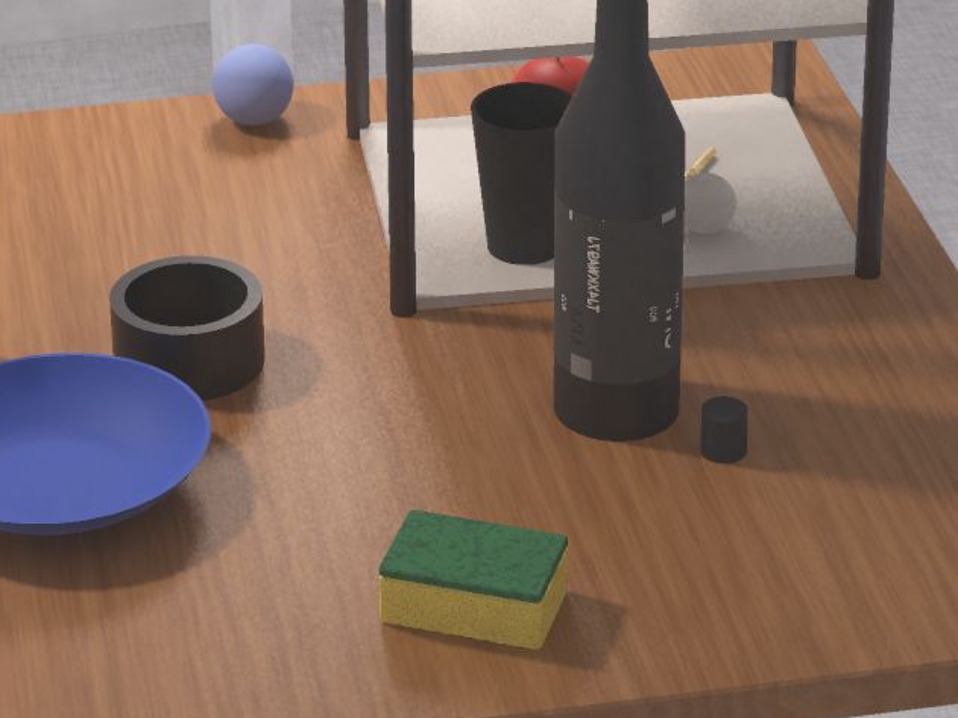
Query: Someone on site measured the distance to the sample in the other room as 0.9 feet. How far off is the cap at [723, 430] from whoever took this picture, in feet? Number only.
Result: 6.7
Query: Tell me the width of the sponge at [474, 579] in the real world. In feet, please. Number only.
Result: 0.2
